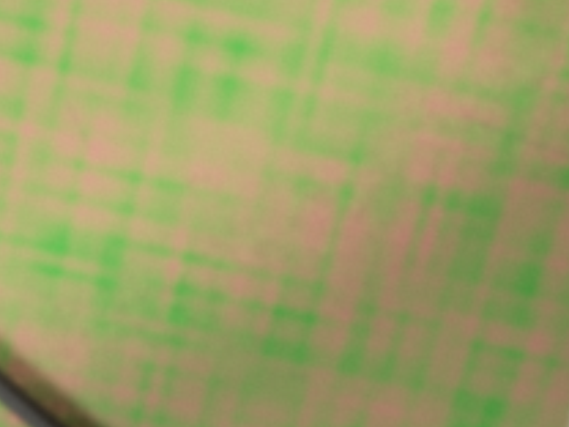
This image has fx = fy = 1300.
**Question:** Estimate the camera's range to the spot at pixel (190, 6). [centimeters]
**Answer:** 16.4 centimetres

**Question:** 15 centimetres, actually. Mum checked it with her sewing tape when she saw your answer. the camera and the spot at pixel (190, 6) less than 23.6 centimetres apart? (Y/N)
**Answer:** Y

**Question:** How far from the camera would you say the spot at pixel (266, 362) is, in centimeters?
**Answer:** 16.3 centimetres

